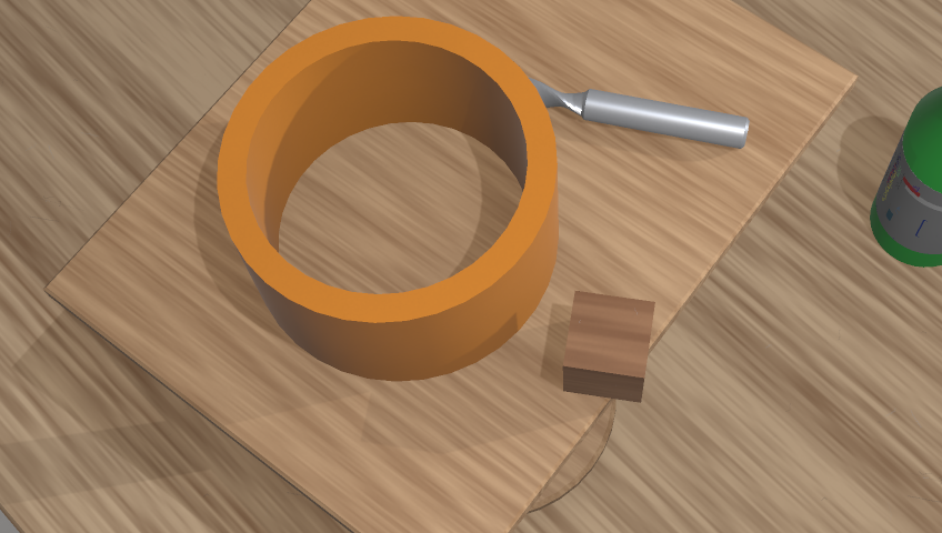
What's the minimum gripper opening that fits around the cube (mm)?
22 mm
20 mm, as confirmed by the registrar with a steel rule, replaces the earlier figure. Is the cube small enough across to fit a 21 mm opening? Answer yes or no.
yes
